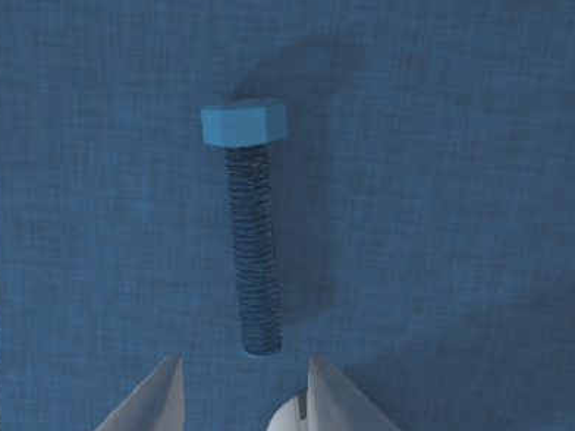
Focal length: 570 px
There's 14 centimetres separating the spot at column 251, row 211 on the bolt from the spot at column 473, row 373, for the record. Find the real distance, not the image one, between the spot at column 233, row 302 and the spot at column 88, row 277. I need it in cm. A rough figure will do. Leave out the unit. 7
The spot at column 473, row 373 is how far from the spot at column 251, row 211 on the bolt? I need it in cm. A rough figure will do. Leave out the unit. 14
